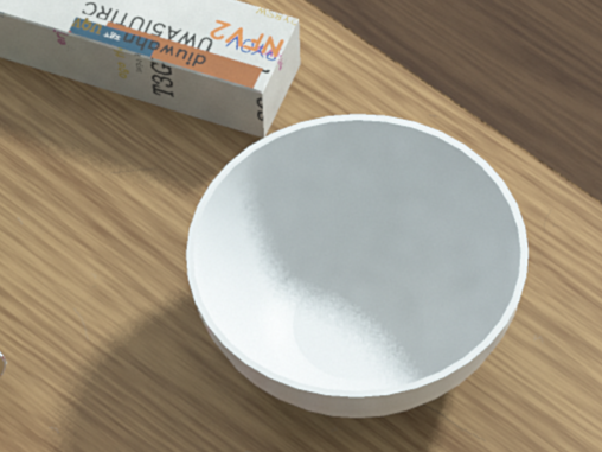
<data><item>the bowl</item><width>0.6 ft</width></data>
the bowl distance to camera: 7.6 ft
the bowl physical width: 0.6 ft
